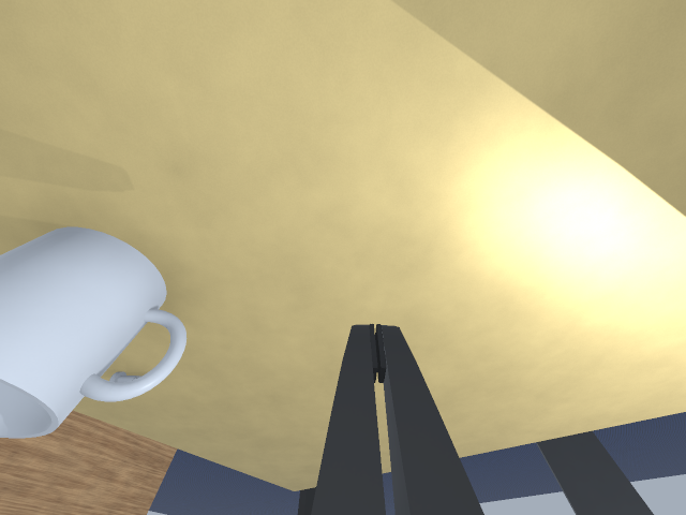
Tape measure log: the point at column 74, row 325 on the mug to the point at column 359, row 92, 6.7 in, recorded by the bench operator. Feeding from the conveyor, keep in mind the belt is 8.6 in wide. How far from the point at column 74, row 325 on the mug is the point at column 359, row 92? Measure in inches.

6.7 in

